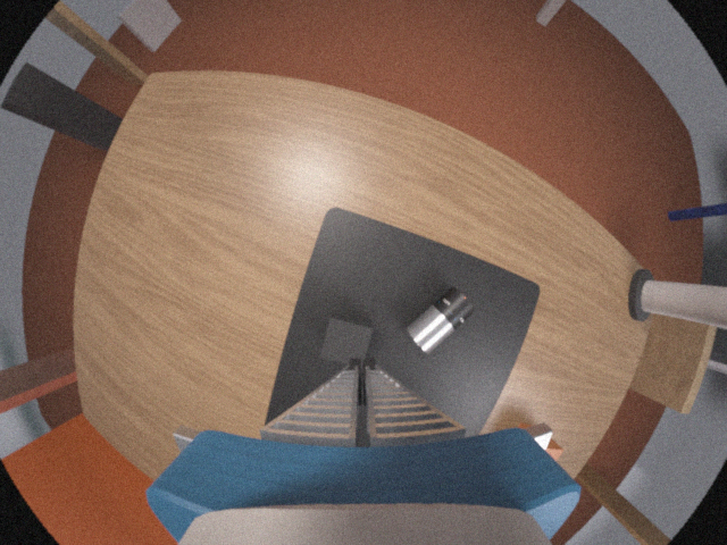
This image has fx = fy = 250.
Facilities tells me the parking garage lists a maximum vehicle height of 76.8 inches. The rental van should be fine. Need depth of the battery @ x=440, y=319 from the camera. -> 8.6 inches.
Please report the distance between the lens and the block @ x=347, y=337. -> 8.3 inches.
